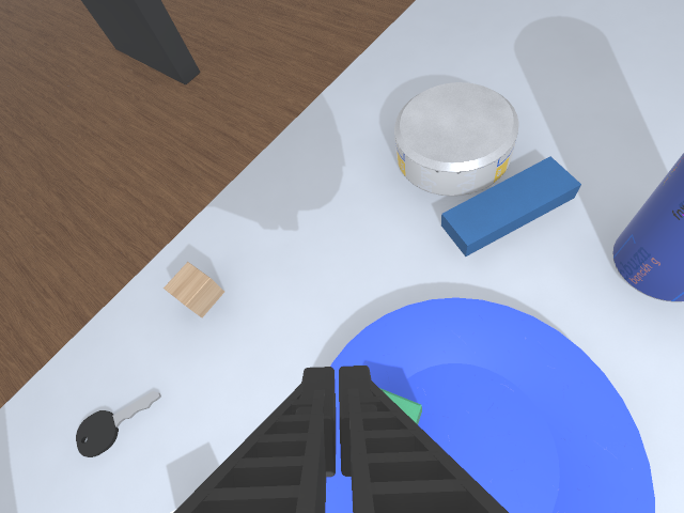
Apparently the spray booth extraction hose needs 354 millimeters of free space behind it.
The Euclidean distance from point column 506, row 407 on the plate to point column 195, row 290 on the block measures 202 millimeters.
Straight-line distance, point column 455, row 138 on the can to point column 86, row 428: 307 millimeters.
